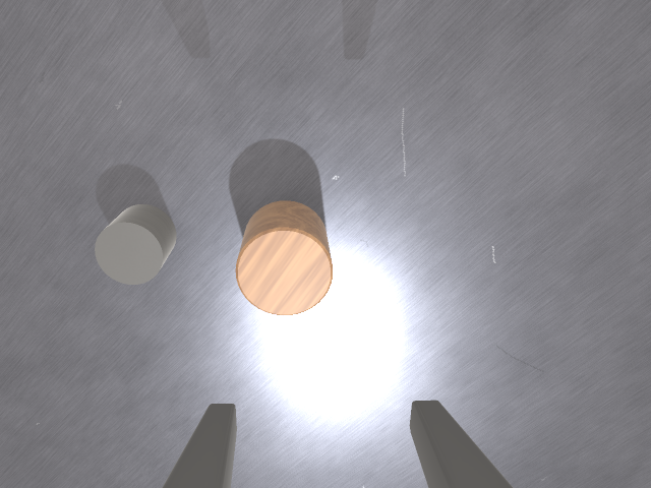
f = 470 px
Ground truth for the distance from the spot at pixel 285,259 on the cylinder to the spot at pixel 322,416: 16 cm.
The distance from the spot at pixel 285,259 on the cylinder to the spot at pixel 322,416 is 16 cm.
